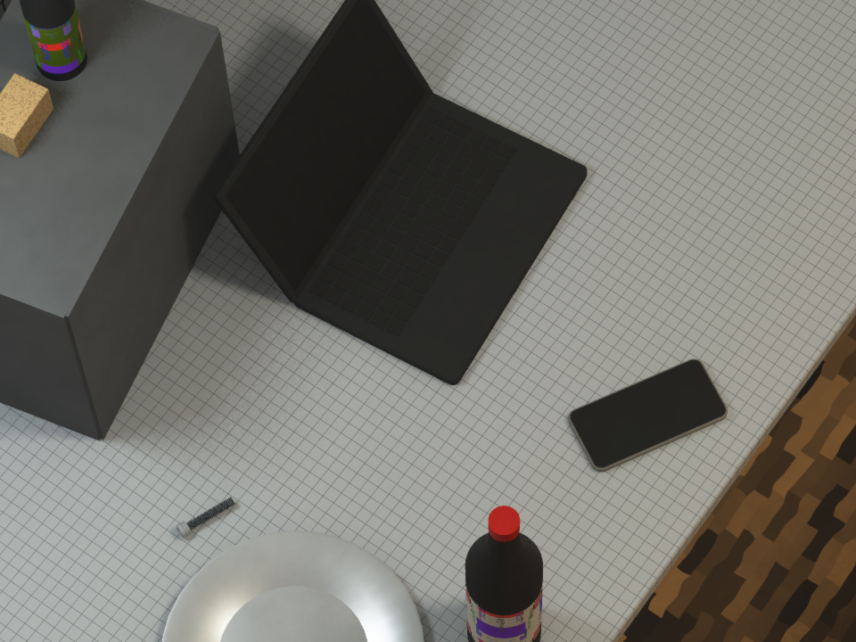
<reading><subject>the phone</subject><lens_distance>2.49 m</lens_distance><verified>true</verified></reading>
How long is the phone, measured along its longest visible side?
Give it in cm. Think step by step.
Depth ≈ 249.0 cm (from the question)
Opposite edges: (581, 444), (714, 385)
Apparent span = √((714 - 581)² + (444 - 385)²) = 145 px
Focal length ≈ 3060 px
Real span = depth × apparent span / focal length = 249.0 × 145 / 3060 = 11.8 cm
